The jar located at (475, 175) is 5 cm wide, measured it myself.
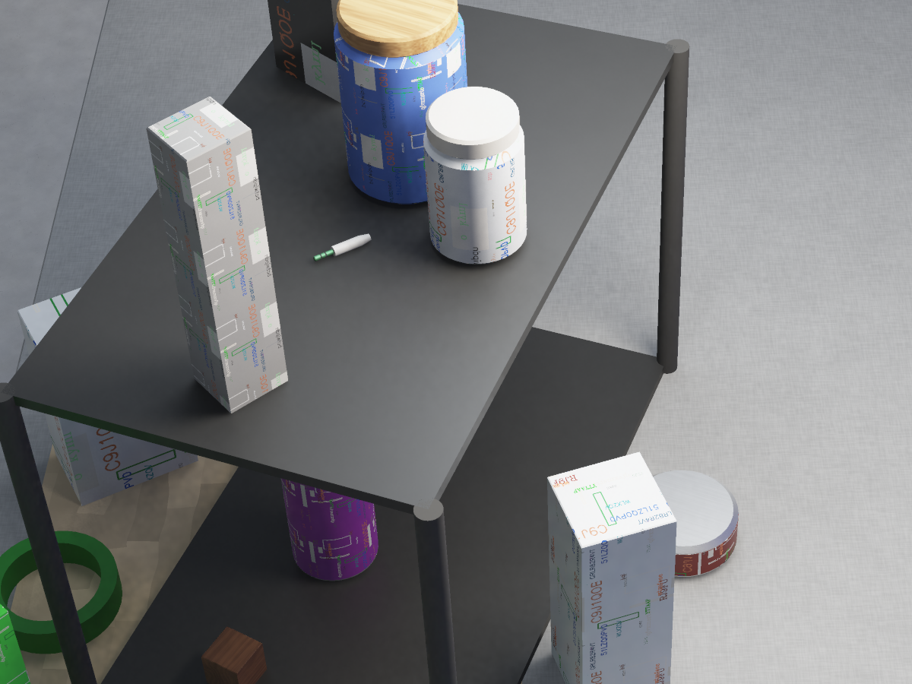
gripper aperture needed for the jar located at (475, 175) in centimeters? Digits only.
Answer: 5
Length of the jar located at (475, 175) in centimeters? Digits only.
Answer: 9
